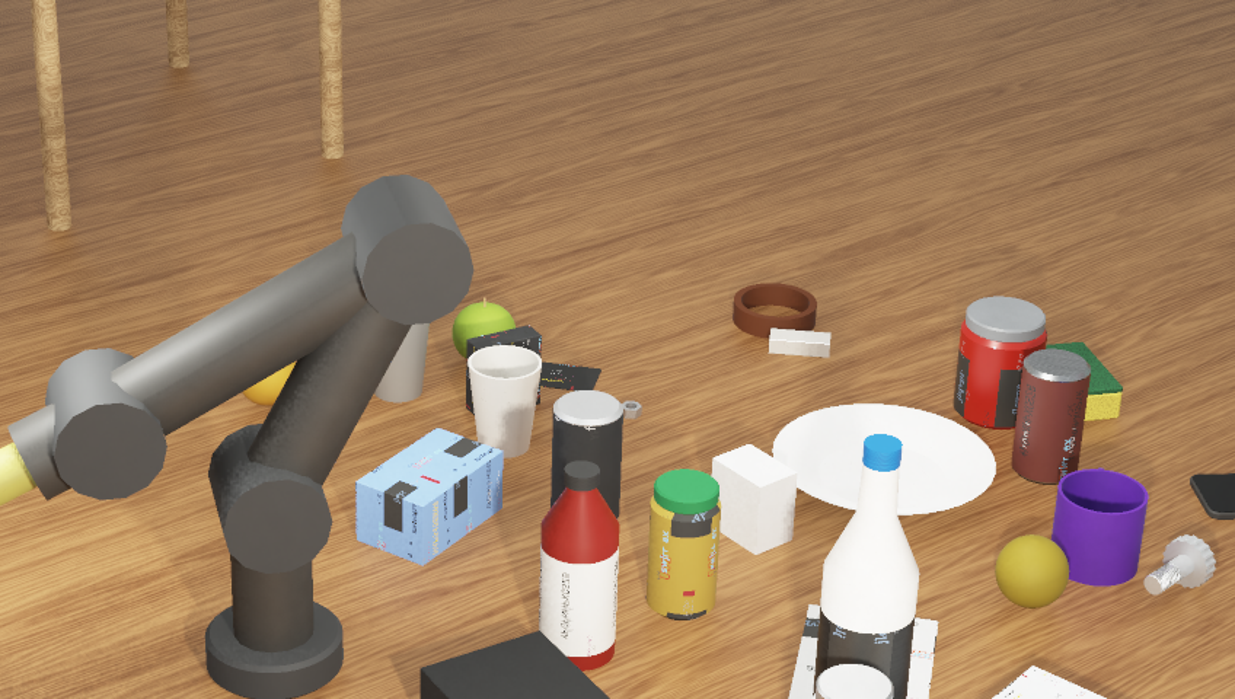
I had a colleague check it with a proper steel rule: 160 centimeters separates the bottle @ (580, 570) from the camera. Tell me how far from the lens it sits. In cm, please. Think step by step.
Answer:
Depth = 160.0 cm (given)
So the depth is 160.0 cm.
